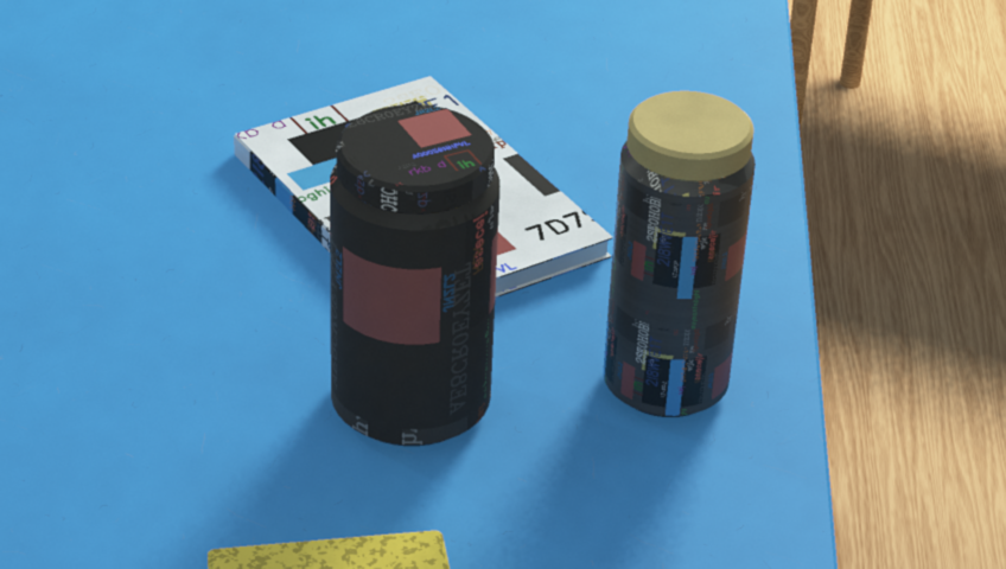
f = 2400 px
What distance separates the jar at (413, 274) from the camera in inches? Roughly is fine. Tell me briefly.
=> Seen from the camera, the jar at (413, 274) lies at a depth of 42 inches.
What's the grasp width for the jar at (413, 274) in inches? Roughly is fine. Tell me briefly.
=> The jar at (413, 274) has a width of 3 inches.
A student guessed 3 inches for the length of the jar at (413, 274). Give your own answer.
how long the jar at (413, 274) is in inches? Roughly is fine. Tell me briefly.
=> The true length of the jar at (413, 274), not its pixel size, is 6 inches.
